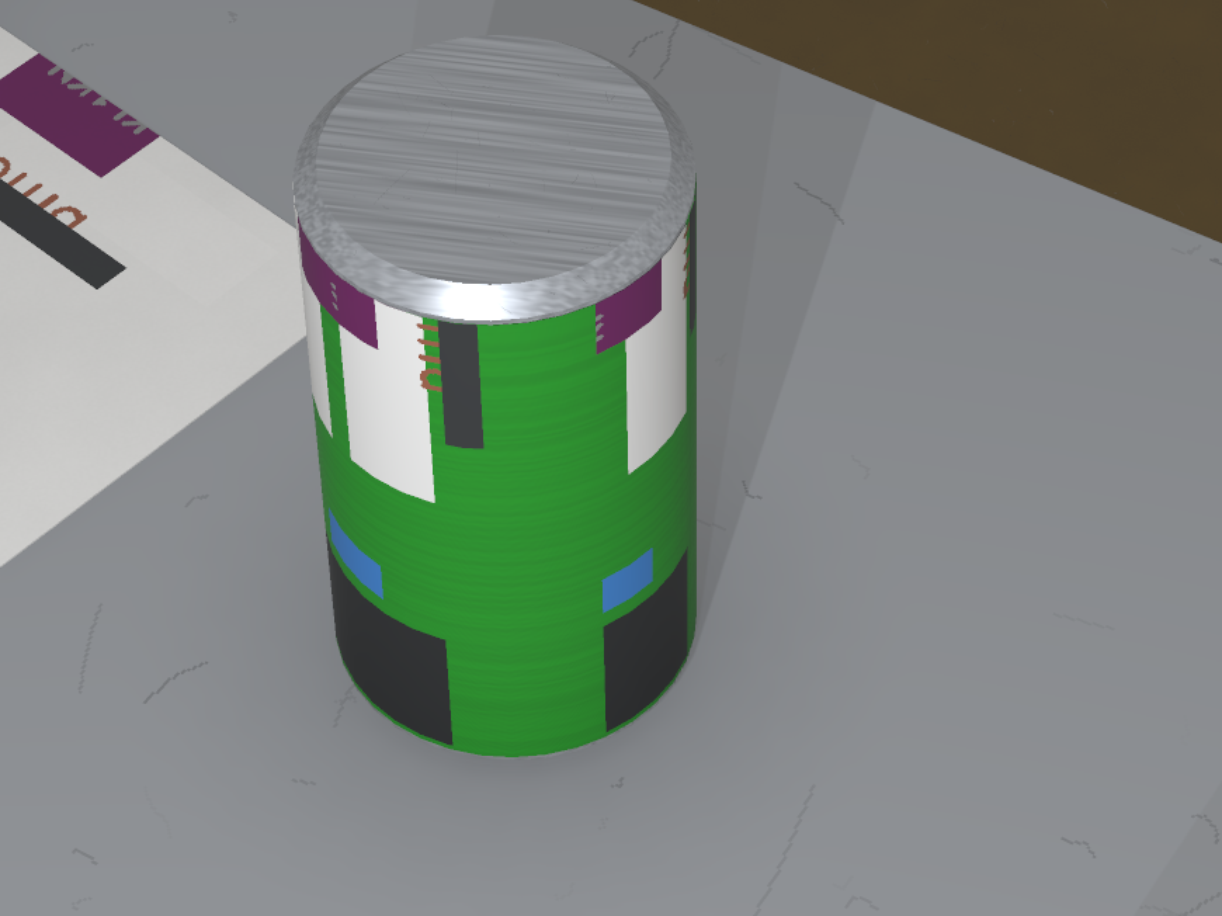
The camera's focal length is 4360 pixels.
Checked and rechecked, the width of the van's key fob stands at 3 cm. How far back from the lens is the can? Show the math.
Real size: about 6.5 cm
Edge pixels: (313, 397), (695, 397)
Size in pixels = 695 - 313 = 382 px
Depth = focal length * real size / size in pixels = 4360 * 6.5 / 382 = 74.2 cm
